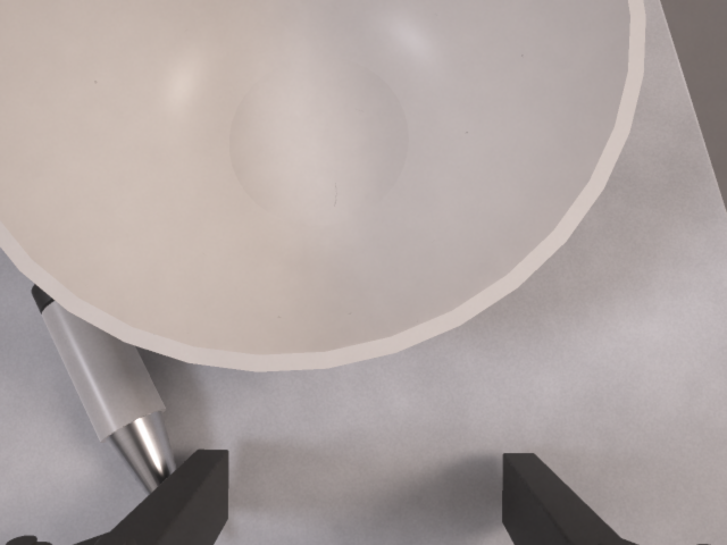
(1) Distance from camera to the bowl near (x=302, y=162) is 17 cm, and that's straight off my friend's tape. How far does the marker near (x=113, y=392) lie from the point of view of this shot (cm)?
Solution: Around 14.5 cm.
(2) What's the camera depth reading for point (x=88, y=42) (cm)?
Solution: Around 14.7 cm.
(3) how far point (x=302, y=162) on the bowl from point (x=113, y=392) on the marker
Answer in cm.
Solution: Around 8.7 cm.
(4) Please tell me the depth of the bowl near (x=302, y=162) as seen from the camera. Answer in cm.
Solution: 17 cm.
